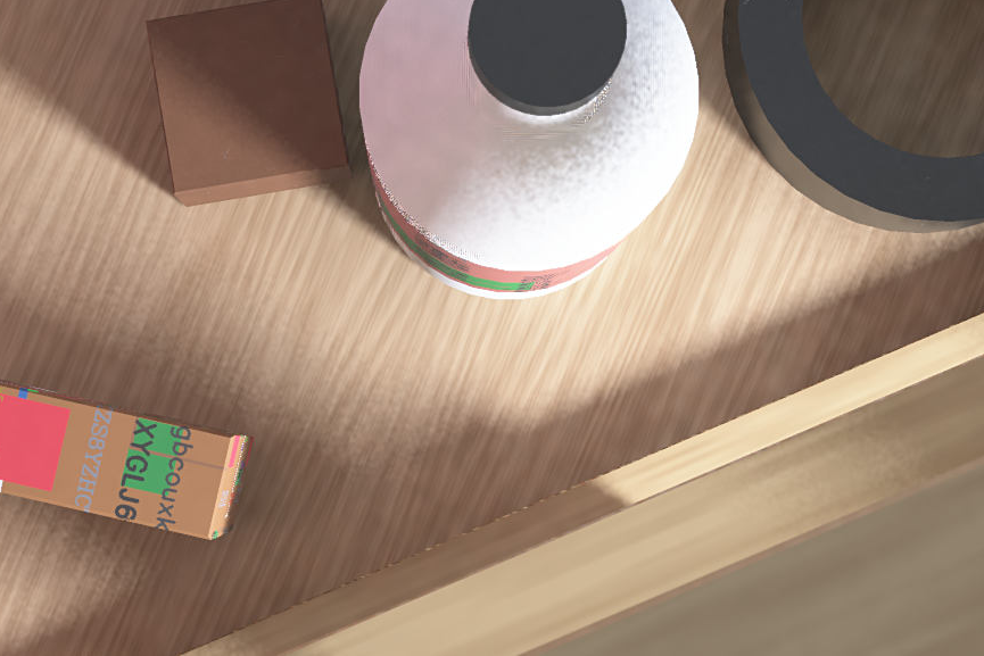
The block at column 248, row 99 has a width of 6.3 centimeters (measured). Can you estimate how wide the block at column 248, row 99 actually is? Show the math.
Physical span ≈ 6.3 cm, as given
So the width is 6.3 cm.
